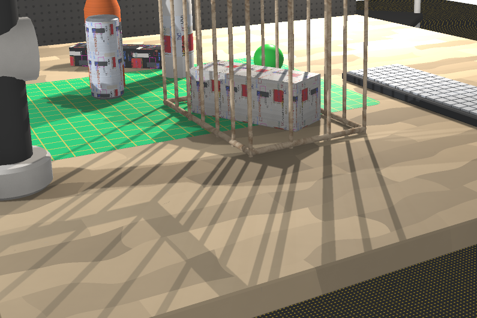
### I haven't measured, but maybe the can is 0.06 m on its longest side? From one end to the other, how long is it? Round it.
approximately 0.14 m

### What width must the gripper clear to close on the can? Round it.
approximately 0.05 m

